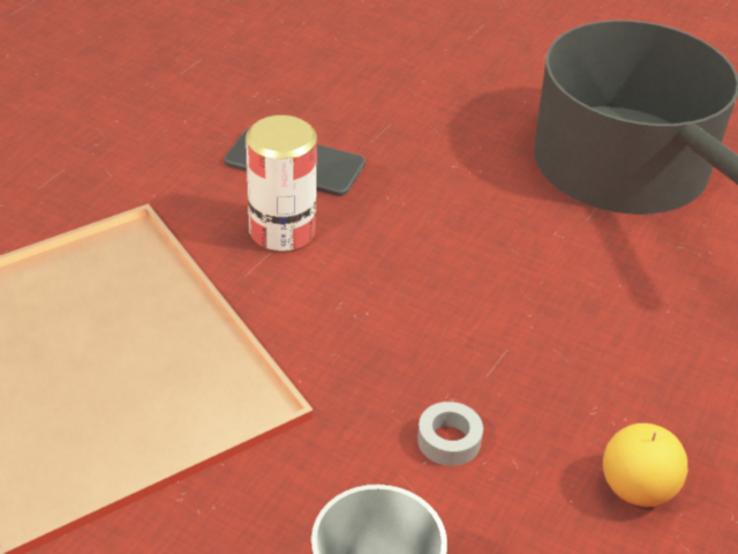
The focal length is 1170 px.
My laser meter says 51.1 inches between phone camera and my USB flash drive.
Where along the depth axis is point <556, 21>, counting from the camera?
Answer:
~59.4 inches
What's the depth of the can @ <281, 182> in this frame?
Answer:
~43.1 inches
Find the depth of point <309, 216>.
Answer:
~45 inches
